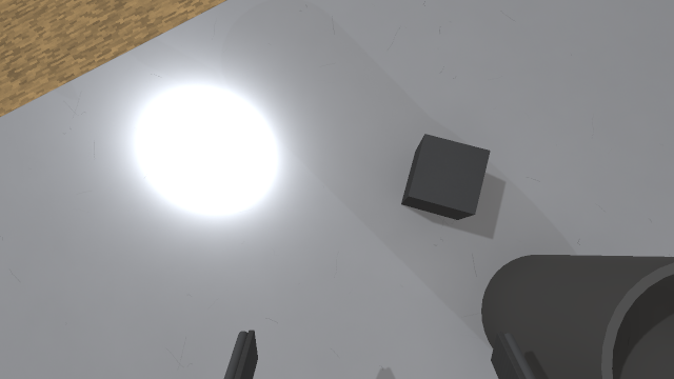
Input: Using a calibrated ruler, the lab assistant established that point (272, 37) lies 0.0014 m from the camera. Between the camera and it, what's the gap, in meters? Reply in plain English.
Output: About 0.255 m, going by the photo. Is 0.0014 m a typo?
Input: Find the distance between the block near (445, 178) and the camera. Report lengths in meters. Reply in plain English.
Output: Around 0.197 m.
